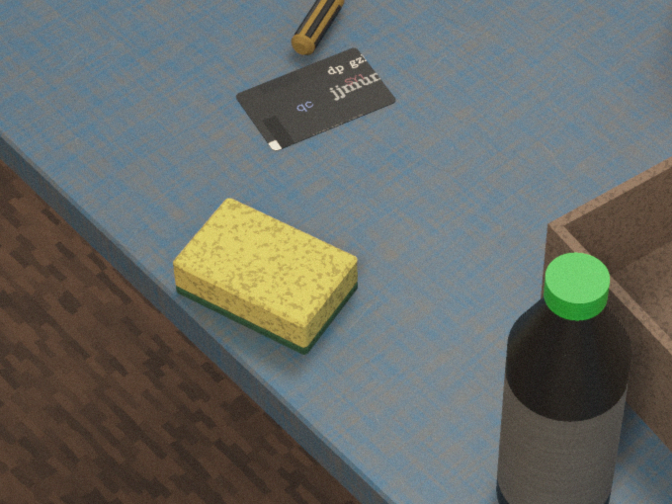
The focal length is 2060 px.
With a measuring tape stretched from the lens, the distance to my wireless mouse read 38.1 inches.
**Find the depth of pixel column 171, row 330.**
It's about 85.2 inches away.

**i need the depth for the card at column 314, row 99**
It's about 50.3 inches away.

